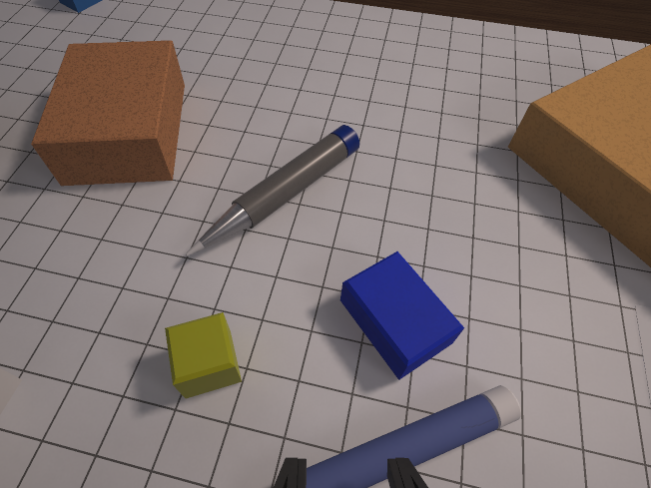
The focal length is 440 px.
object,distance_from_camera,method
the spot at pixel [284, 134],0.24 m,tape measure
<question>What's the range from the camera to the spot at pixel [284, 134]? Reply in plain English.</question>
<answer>0.24 m, as you mentioned.</answer>
